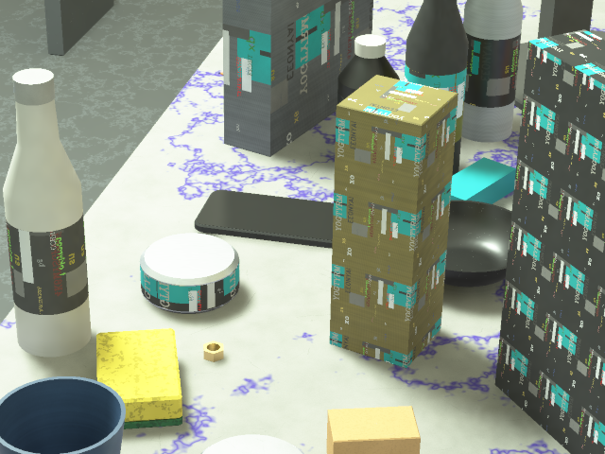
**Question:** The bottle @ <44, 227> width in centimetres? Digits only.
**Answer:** 5.8

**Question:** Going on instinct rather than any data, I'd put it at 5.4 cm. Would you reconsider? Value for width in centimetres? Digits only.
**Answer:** 5.8

